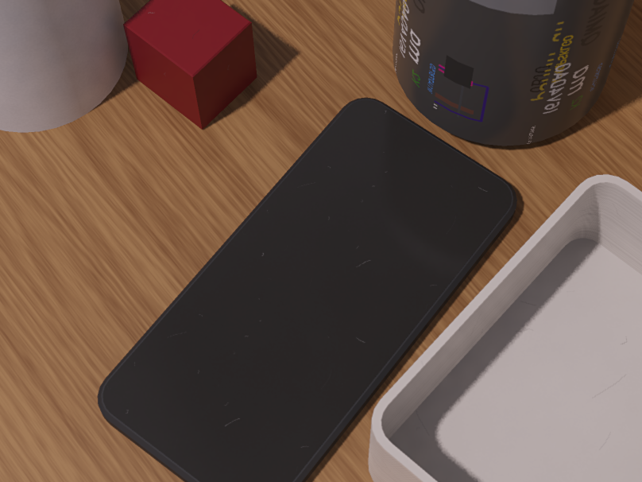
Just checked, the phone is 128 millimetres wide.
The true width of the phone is 128 millimetres.
